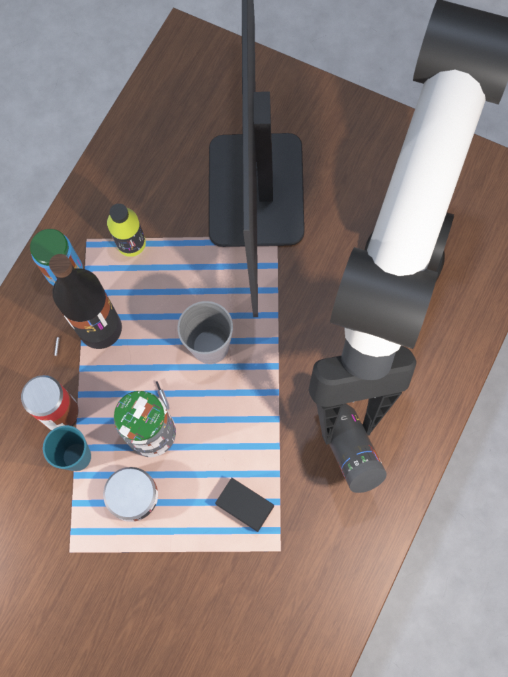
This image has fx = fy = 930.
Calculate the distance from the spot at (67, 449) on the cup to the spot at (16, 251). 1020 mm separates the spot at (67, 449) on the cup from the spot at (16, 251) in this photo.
1020 mm
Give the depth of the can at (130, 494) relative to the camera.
1630 mm
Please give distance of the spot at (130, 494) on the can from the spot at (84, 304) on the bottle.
345 mm
